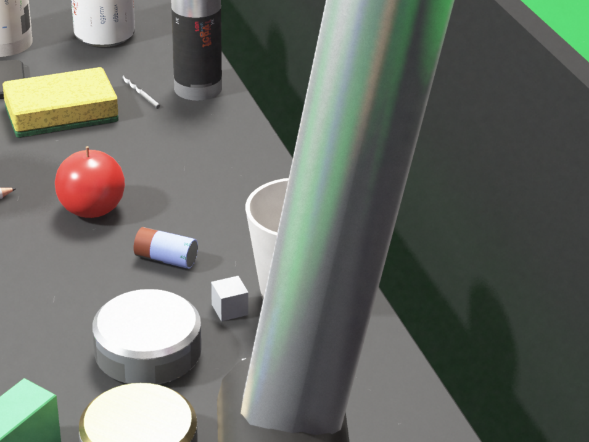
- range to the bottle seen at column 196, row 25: 55.7 inches.
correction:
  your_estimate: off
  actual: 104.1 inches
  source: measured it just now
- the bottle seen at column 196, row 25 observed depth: 104.1 inches.
